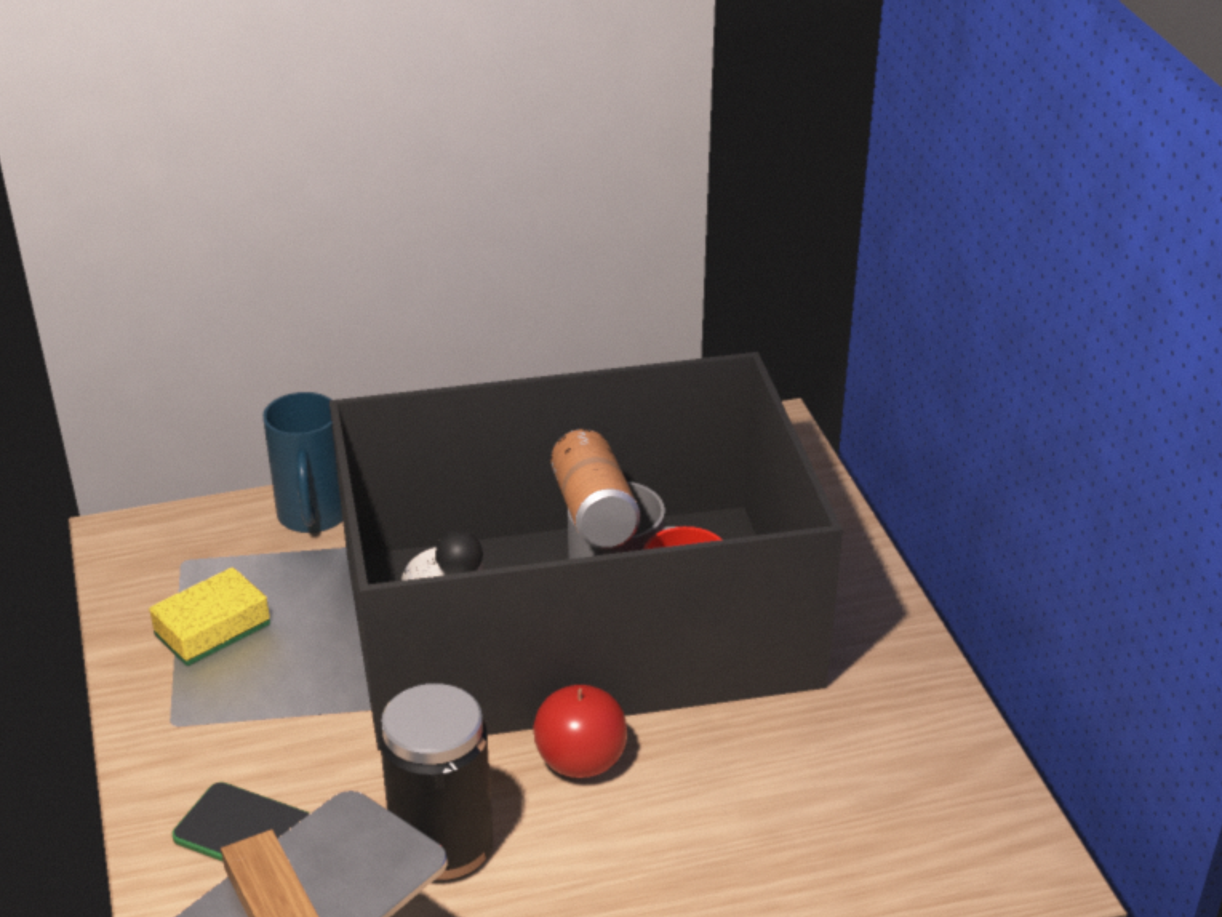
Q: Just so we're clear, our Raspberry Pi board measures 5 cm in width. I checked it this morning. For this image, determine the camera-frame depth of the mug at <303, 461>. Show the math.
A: Real span ≈ 5.9 cm
Edge pixels: (270, 465), (335, 460)
Span in the image = sqrt((335 - 270)^2 + (465 - 460)^2) = 65 px
Focal length ≈ 1920 px
Depth = focal length * real span / span in the image = 1920 * 5.9 / 65 = 174.3 cm
